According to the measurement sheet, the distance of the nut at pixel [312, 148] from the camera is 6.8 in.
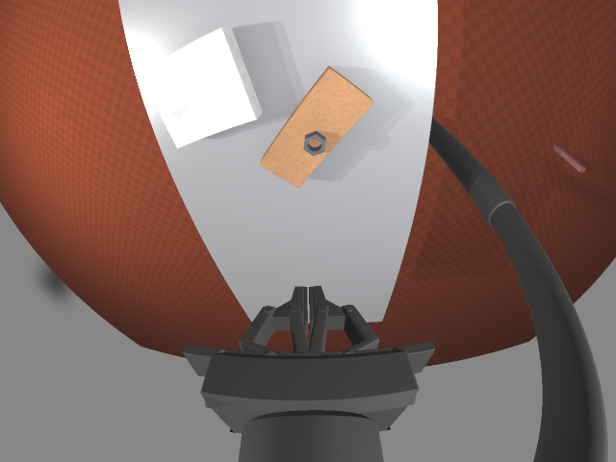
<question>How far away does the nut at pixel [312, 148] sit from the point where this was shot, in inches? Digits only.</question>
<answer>6.8</answer>
